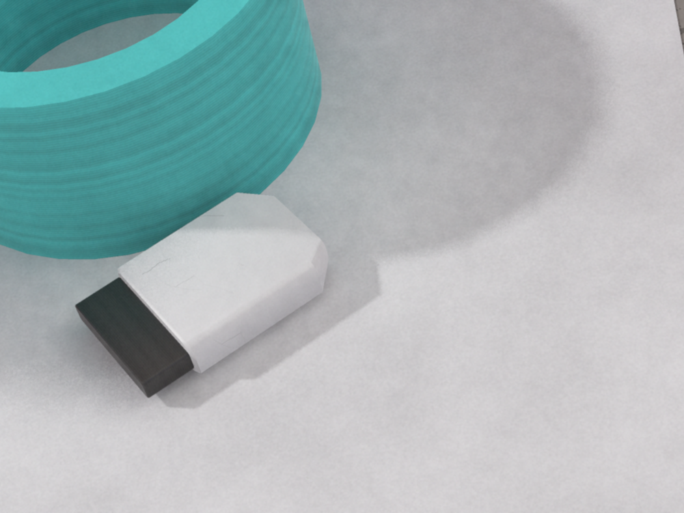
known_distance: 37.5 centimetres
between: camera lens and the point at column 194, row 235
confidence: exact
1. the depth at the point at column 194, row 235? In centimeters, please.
37.5 cm
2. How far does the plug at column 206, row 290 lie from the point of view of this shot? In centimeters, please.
roughly 36.3 cm
